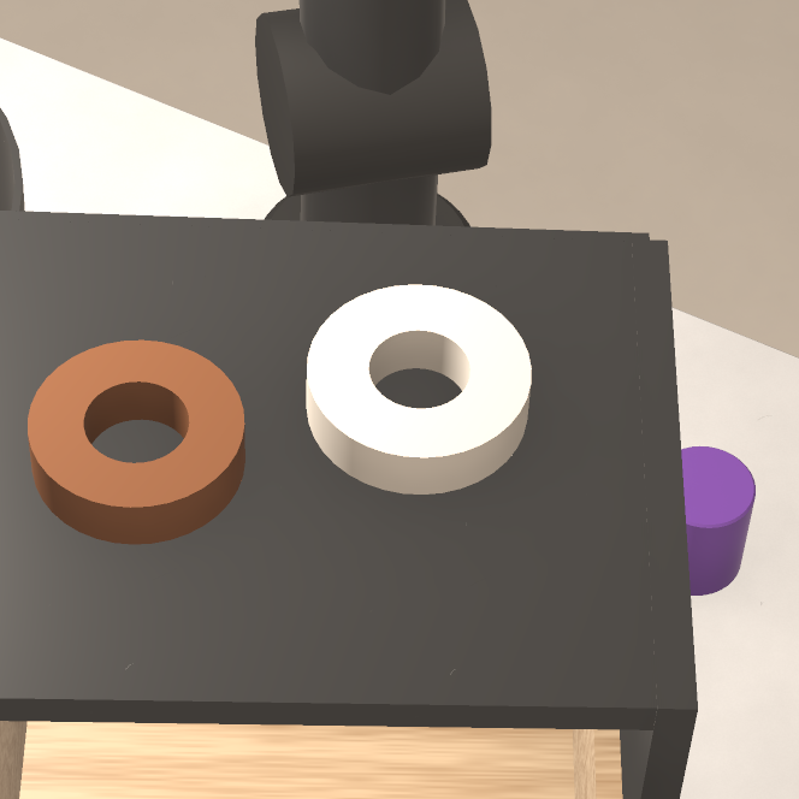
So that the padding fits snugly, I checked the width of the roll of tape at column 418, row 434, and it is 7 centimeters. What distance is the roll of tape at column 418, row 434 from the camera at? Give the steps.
True span ≈ 7.0 cm (your figure)
Edges: (307, 389), (530, 389)
Apparent span = 530 - 307 = 223 px
Focal length ≈ 2870 px
Distance from the camera = focal length × true span / apparent span = 2870 × 7.0 / 223 = 90.1 cm
